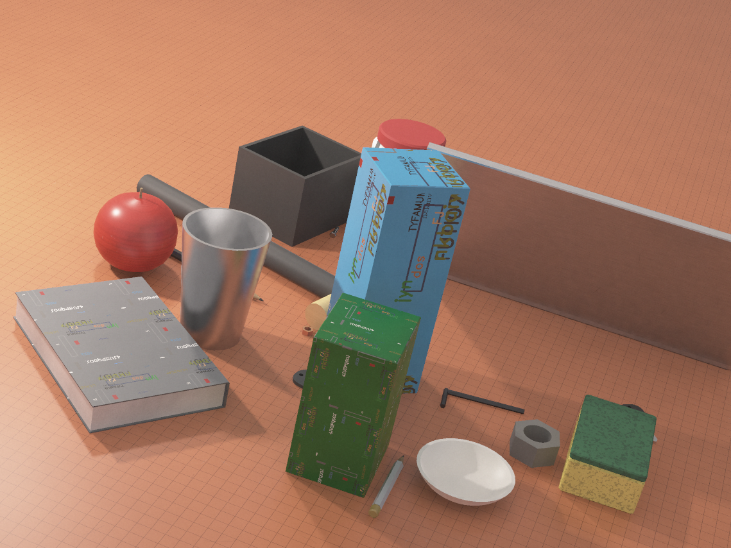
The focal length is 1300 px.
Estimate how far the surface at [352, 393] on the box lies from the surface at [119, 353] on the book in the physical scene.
Estimated: 8.6 inches.
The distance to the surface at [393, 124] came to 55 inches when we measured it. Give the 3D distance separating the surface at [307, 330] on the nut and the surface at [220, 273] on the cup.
Straight line: 5.2 inches.
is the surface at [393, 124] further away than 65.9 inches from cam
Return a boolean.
False
